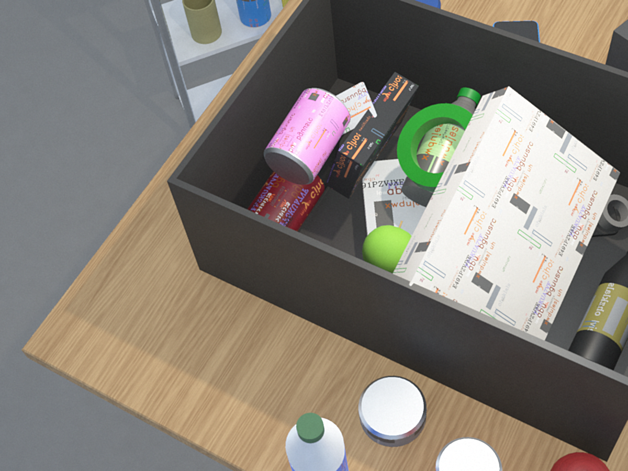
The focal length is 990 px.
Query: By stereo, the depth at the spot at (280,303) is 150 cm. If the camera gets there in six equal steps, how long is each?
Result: That comes to 25 cm.
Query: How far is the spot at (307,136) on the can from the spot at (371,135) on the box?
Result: I get 10.9 cm.
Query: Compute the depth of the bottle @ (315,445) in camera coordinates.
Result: Depth: 119.7 cm.
